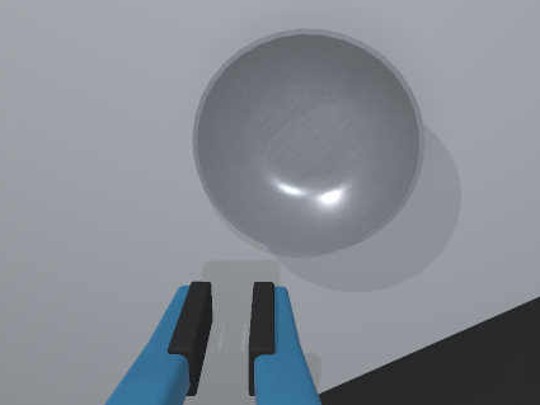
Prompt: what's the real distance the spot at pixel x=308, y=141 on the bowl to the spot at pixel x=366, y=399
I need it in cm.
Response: 64.7 cm

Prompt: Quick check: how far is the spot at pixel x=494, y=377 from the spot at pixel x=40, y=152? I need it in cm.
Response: 68.4 cm

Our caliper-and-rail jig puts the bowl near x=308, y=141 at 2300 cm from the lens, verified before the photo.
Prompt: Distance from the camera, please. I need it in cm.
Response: About 29.1 cm, going by the photo. Is 2300 cm a typo?

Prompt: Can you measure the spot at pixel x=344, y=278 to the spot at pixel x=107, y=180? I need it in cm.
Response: 20.2 cm

